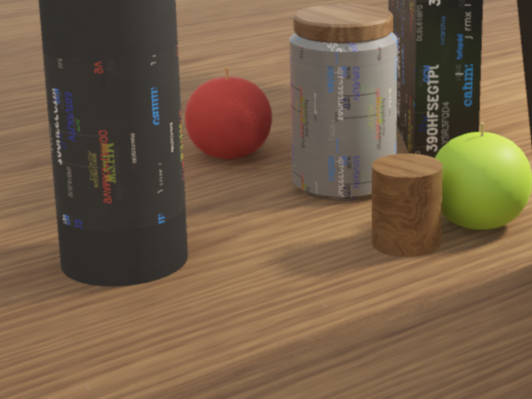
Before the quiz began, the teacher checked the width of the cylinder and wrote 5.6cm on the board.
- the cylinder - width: 5.6cm.
